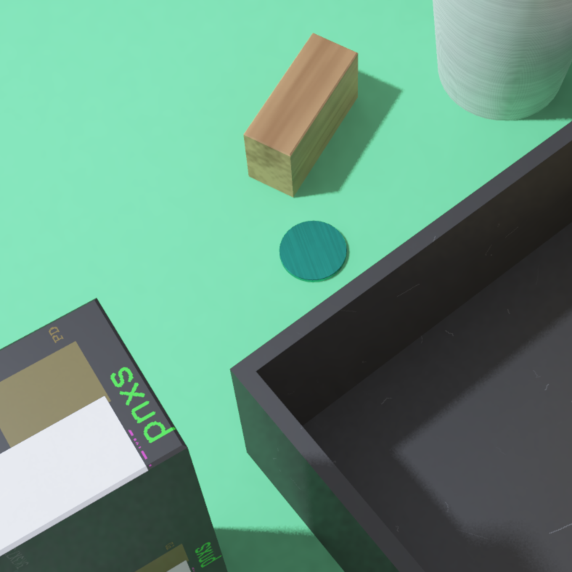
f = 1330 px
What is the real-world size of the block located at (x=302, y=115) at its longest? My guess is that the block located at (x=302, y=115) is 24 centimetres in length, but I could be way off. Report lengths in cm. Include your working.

Distance ≈ 49.8 cm
Endpoints: (258, 180), (344, 47)
Size in pixels = √((344 − 258)² + (180 − 47)²) = 158 px
Actual size = distance × size in pixels / focal length = 49.8 × 158 / 1330 = 5.9 cm
